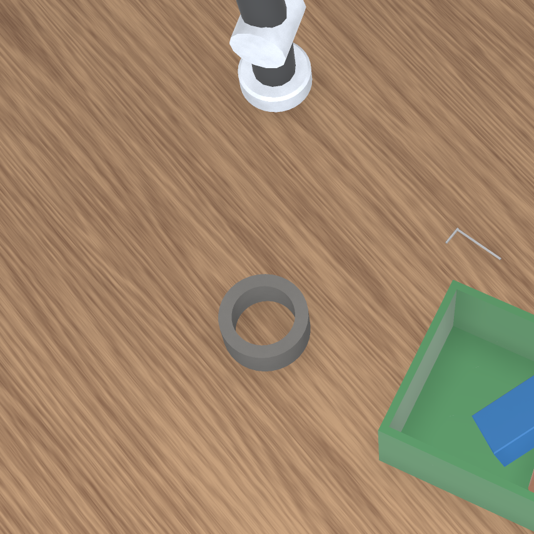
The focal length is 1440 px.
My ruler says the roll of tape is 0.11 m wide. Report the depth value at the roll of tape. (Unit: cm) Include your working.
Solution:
Physical size = 11.0 cm (given)
Opposite edges: (221, 333), (307, 311)
Size in the image = √((307 − 221)² + (333 − 311)²) = 89 px
Depth = focal length × physical size / size in the image = 1440 × 11.0 / 89 = 178.0 cm
